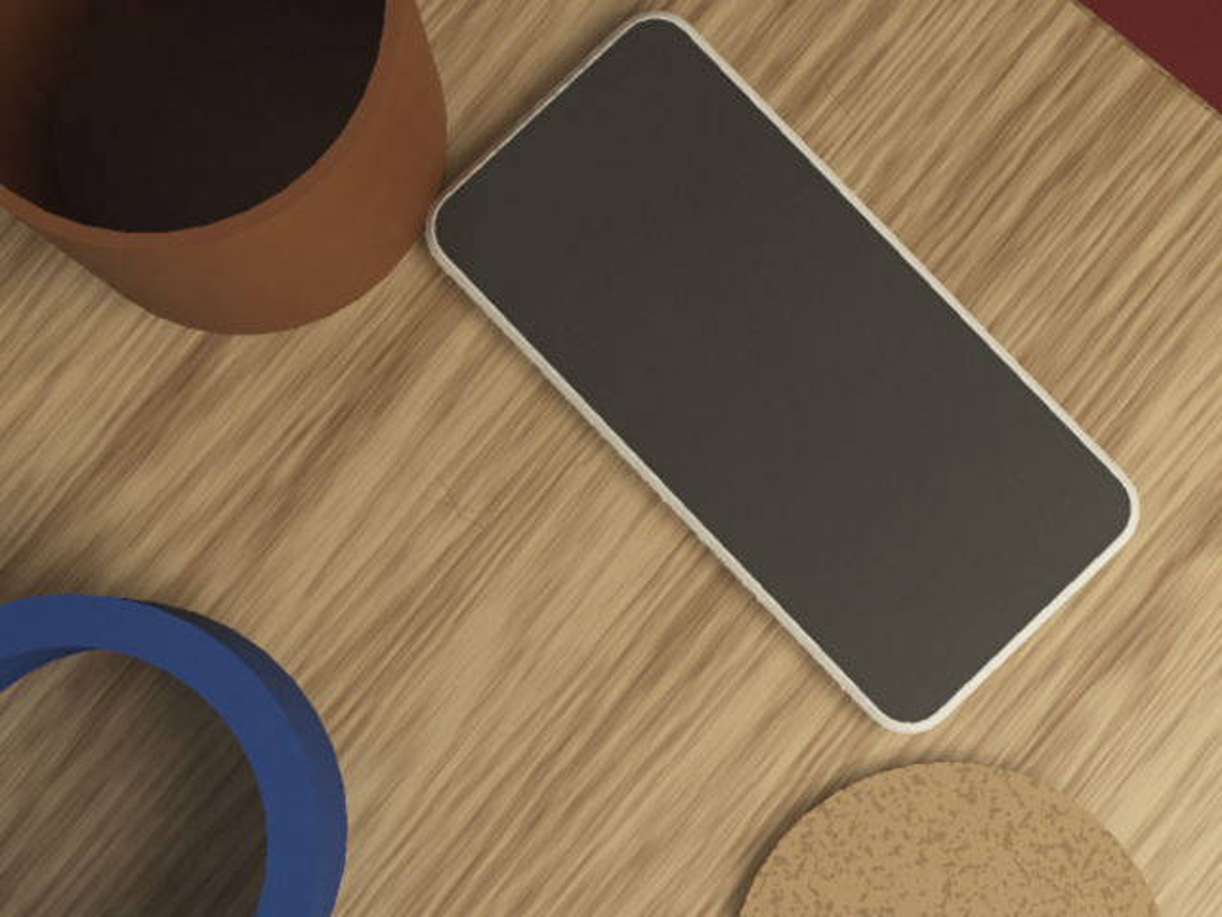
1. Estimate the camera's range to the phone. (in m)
approximately 0.526 m
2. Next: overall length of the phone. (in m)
approximately 0.151 m
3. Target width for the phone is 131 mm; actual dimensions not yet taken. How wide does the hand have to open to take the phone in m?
approximately 0.073 m
